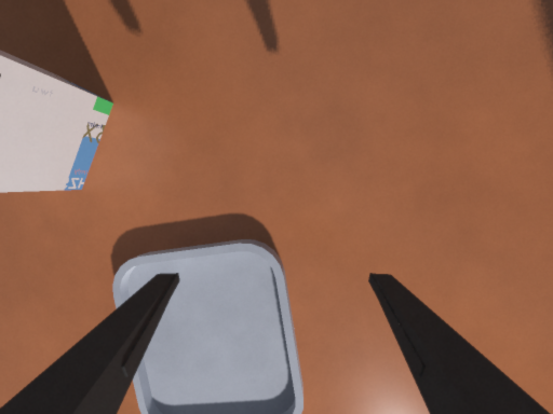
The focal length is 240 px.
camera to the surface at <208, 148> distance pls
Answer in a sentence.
The surface at <208, 148> sits 173mm from the camera.

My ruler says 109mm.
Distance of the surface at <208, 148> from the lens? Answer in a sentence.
The surface at <208, 148> has a depth from the camera of 109mm.

